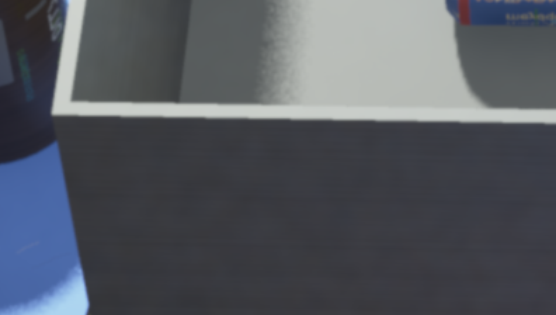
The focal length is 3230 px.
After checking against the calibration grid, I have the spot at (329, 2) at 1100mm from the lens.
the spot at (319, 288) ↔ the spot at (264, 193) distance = 45mm.
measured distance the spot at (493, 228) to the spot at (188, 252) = 86mm.
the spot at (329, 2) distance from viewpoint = 1100mm.
